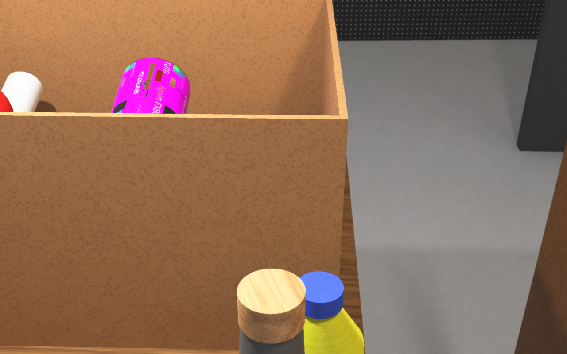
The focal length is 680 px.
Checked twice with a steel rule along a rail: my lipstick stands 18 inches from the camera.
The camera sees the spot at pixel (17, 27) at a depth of 29 inches.
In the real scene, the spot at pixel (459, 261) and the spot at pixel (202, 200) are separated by 61 inches, point to point.
